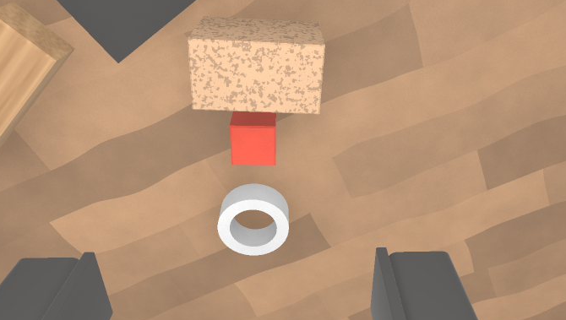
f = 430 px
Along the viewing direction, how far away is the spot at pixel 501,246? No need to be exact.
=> 33 cm
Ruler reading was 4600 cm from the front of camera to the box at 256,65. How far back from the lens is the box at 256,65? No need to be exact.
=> That 4600 cm doesn't fit this picture. I'd estimate 21 cm.
